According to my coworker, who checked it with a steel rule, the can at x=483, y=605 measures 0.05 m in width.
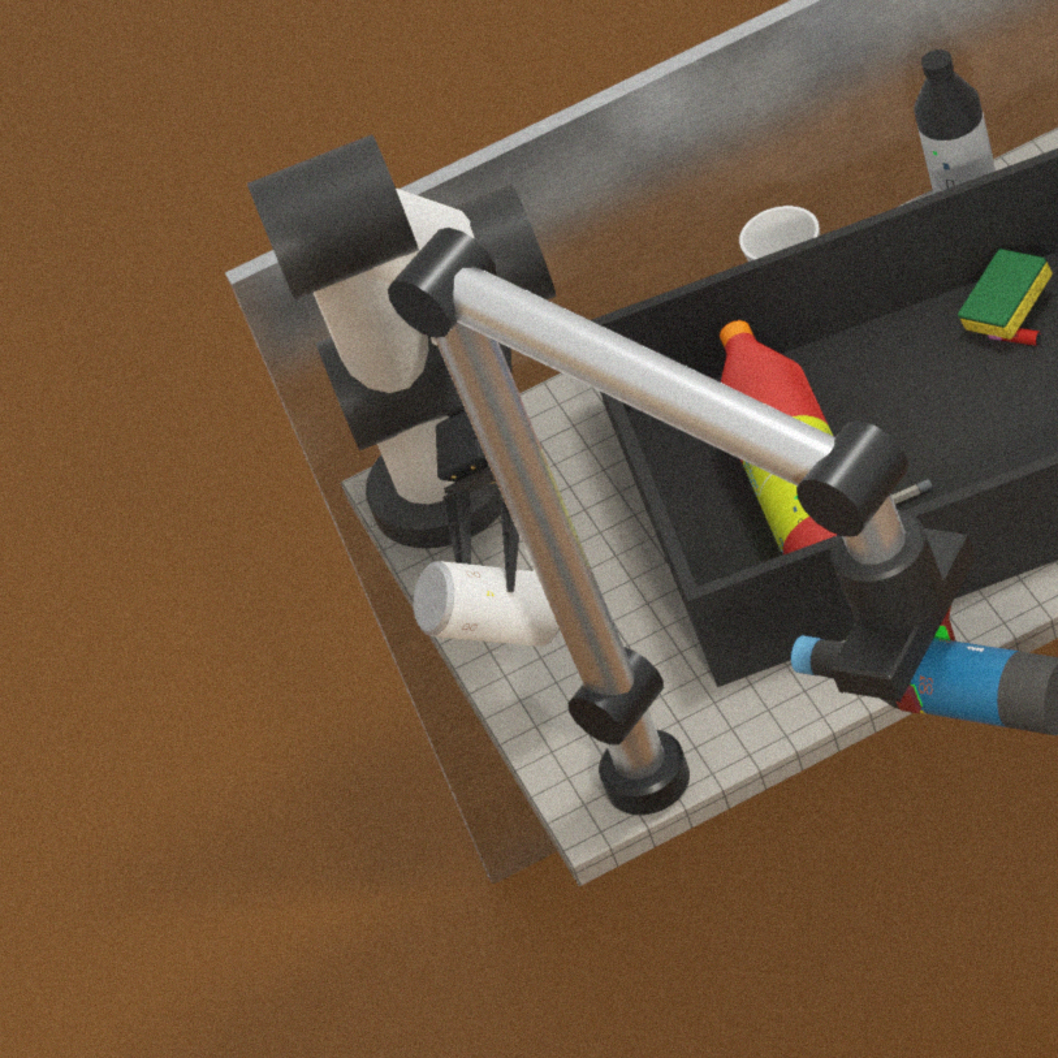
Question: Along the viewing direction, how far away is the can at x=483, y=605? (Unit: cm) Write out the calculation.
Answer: Real size ≈ 5.0 cm (given)
Opposite edges: (483, 641), (490, 568)
Apparent size = √((490 − 483)² + (641 − 568)²) = 73 px
Focal length ≈ 3710 px
Depth = focal length × real size / apparent size = 3710 × 5.0 / 73 = 254.1 cm
